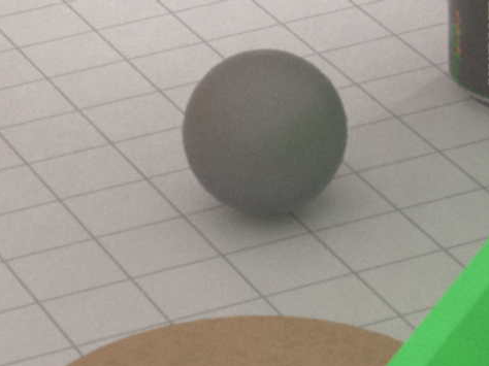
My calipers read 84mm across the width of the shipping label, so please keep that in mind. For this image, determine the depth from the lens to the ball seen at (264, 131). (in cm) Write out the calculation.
Real span ≈ 3.9 cm
Edge pixels: (202, 77), (326, 185)
Apparent span = √((326 − 202)² + (185 − 77)²) = 164 px
Focal length ≈ 2770 px
Depth = focal length × real span ÷ apparent span = 2770 × 3.9 ÷ 164 = 65.9 cm
